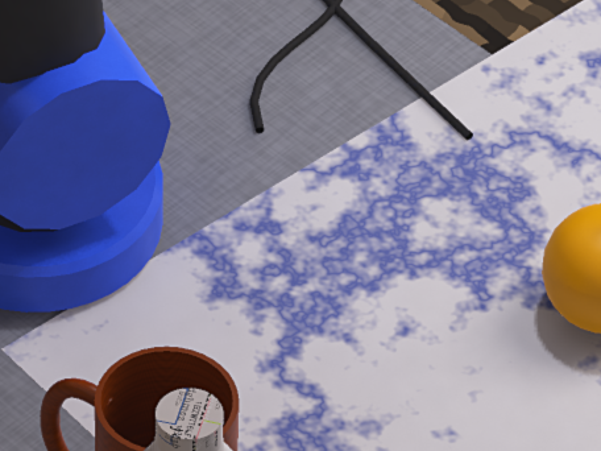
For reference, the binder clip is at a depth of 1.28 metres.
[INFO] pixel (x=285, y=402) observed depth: 2.95 metres
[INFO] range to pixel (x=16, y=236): 2.97 metres
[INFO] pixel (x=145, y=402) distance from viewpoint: 2.84 metres
